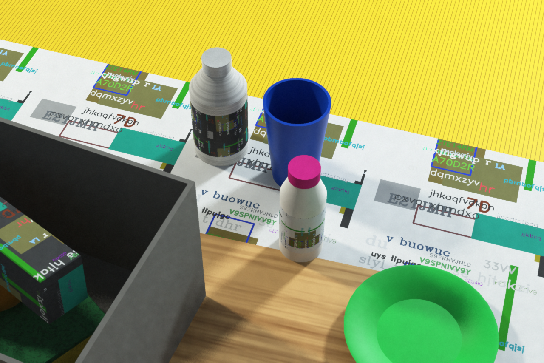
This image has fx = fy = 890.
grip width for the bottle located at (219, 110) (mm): 59
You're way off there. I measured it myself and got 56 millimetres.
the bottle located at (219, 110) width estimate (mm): 56
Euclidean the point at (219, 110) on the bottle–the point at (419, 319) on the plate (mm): 273
